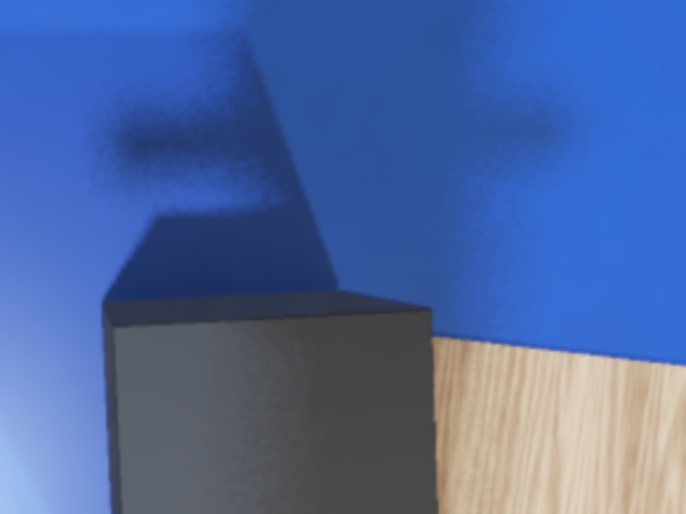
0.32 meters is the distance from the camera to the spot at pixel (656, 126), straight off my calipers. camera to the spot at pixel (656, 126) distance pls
0.32 meters
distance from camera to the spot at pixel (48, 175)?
~0.28 meters
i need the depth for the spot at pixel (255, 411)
~0.215 meters
